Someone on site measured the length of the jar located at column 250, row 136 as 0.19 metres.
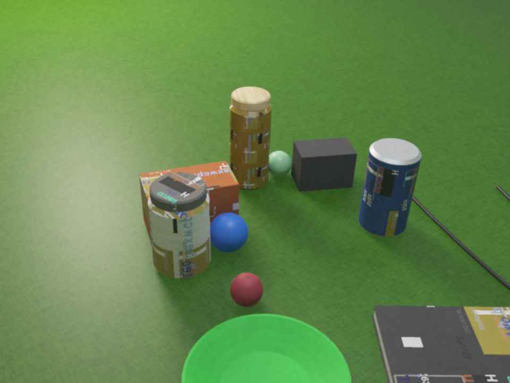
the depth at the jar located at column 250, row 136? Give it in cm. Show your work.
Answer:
Real size ≈ 19.0 cm (from the question)
Opposite edges: (250, 86), (250, 189)
Size in the image = 189 − 86 = 103 px
Focal length ≈ 570 px
Distance from the camera = focal length × real size ÷ size in the image = 570 × 19.0 ÷ 103 = 105.1 cm
